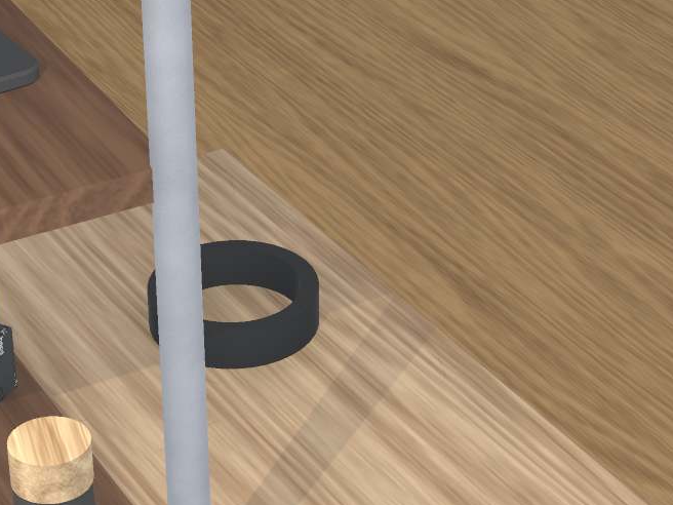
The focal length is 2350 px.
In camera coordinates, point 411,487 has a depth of 1.198 m.
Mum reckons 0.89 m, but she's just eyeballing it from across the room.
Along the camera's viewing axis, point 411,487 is 1.198 m out.
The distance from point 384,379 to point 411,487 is 0.097 m.
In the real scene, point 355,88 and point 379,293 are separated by 1.643 m, point to point.
